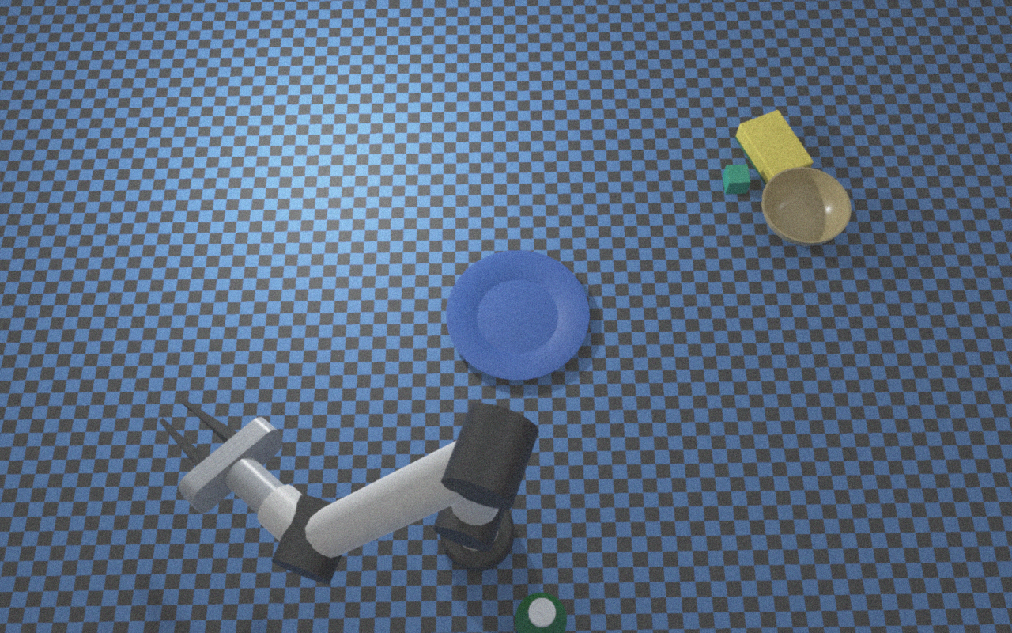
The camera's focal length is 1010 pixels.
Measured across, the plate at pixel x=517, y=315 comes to 20 centimeters.
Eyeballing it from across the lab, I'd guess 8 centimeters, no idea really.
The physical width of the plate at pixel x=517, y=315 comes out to 20 centimeters.
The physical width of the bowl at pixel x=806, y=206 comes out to 13 centimeters.
